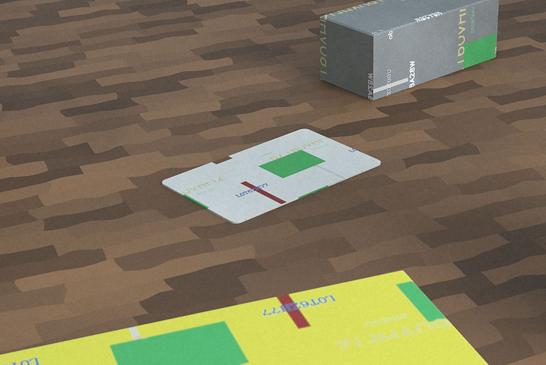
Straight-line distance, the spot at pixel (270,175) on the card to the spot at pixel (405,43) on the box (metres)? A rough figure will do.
0.12 metres
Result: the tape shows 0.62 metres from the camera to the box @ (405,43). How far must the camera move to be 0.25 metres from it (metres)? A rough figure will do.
0.37 metres
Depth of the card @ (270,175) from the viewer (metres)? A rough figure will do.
0.54 metres
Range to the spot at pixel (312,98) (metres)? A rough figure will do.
0.63 metres
